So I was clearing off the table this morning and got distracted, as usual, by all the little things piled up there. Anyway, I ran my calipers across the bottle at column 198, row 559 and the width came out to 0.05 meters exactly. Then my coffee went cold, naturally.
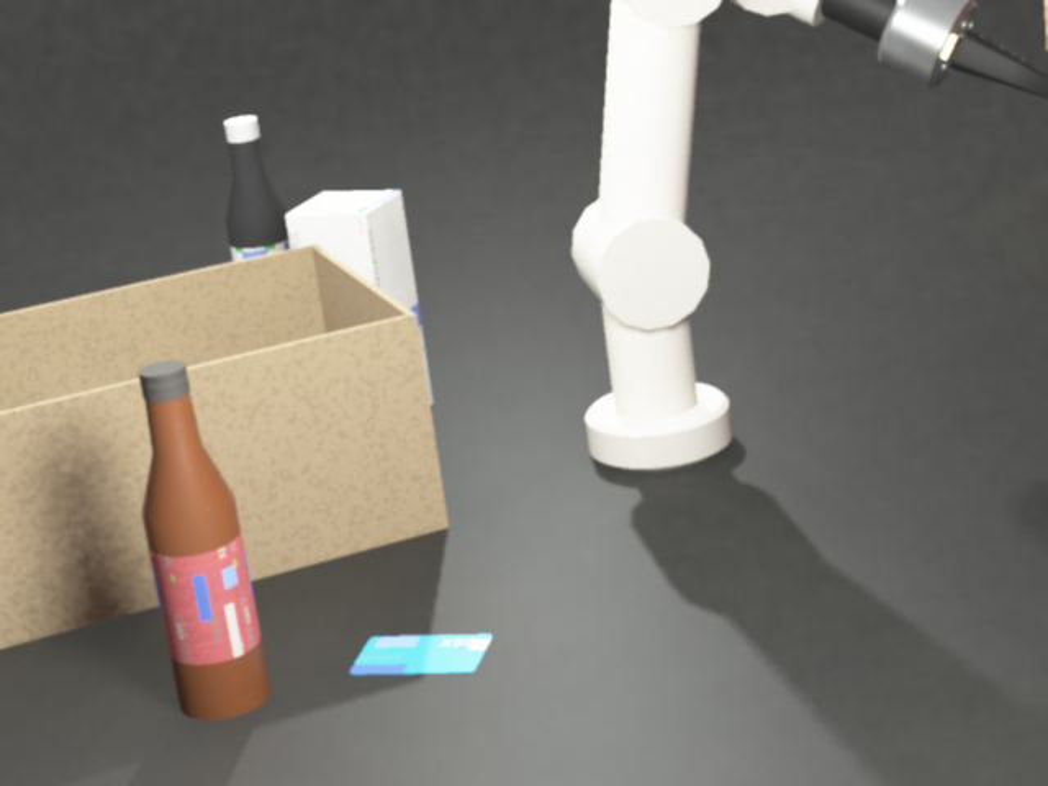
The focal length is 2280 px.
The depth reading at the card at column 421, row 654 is 1.33 meters.
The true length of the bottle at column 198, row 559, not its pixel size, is 0.2 meters.
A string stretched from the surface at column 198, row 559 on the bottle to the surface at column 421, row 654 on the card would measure 0.15 meters.
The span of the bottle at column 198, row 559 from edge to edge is 0.05 meters.
